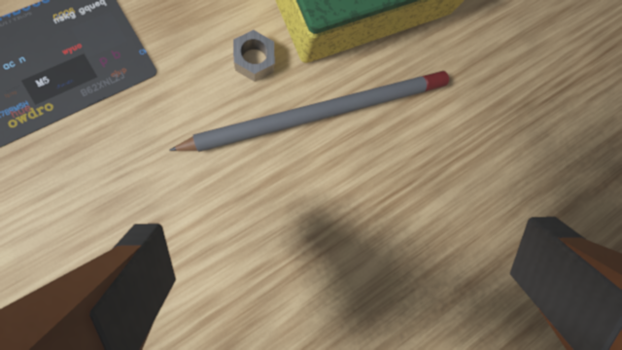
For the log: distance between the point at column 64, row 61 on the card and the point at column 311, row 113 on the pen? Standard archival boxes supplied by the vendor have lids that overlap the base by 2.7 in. 4.6 in.
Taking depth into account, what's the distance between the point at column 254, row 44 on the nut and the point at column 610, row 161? 8.7 in.
